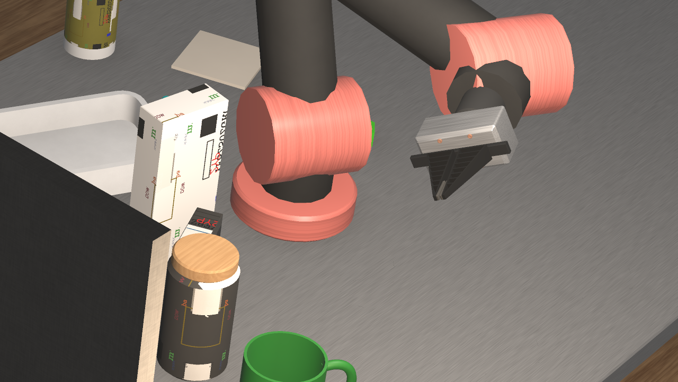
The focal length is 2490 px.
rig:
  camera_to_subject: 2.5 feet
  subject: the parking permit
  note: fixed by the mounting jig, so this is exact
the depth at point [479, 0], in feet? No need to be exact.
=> 11
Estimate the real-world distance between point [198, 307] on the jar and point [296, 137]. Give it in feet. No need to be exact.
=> 1
